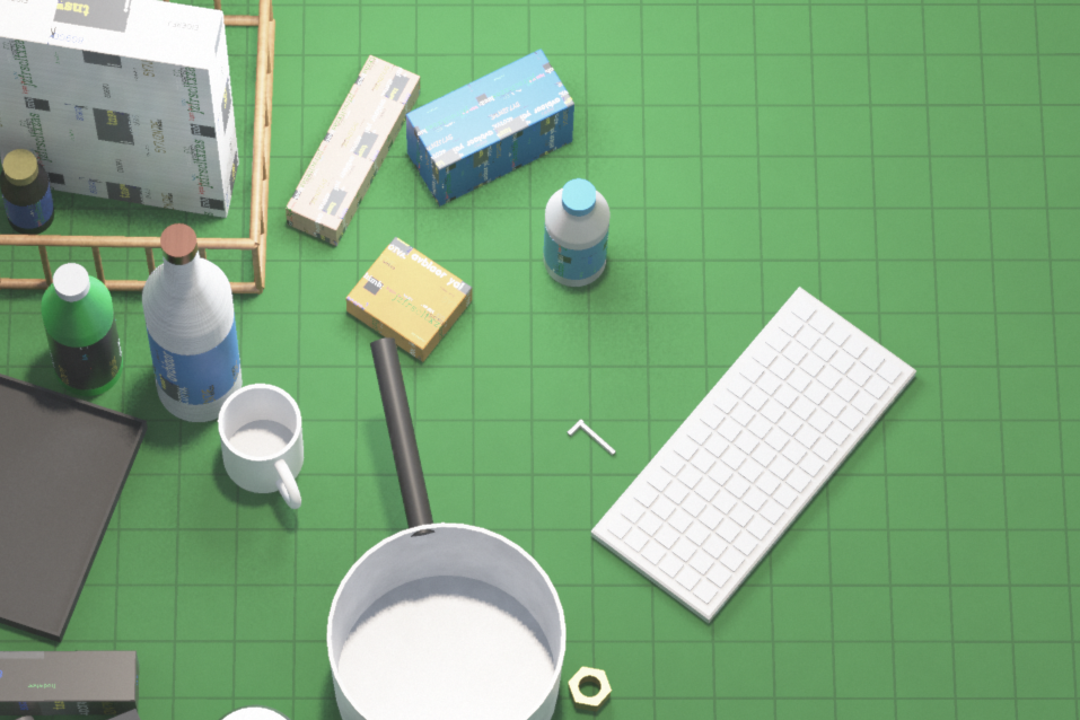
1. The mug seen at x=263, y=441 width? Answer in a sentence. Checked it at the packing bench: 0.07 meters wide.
In reality, the mug seen at x=263, y=441 is 0.07 meters wide.
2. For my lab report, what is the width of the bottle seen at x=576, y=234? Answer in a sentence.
The width across the bottle seen at x=576, y=234 works out to 0.06 meters.
